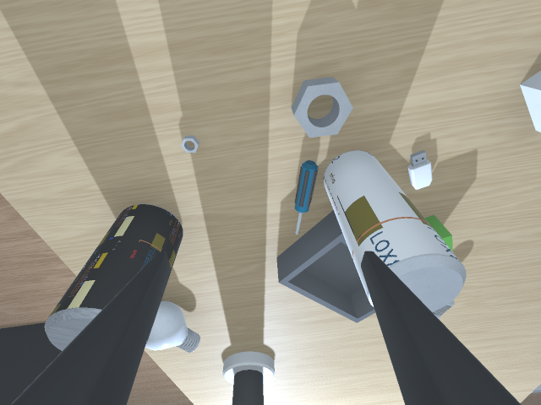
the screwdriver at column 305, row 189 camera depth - 24.4 centimeters
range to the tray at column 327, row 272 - 33.3 centimeters
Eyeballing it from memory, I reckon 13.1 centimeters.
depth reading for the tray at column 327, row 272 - 33.3 centimeters
